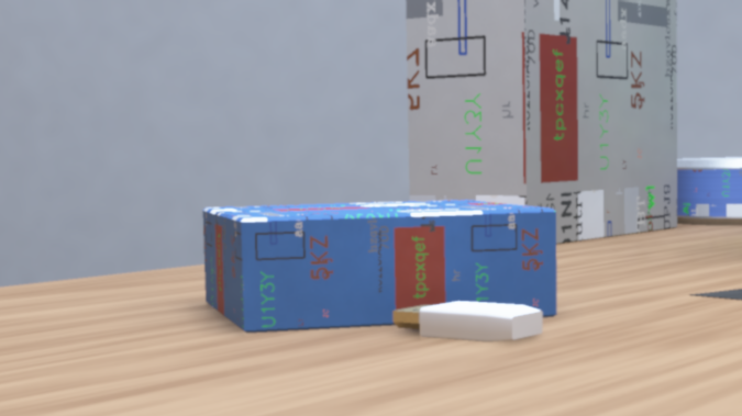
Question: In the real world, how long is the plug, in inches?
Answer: 1.5 inches

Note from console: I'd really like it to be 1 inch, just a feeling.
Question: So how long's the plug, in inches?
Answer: 1.5 inches

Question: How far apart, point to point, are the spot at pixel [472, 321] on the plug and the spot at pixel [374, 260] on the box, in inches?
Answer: 1.6 inches

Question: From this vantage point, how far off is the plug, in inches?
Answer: 13 inches

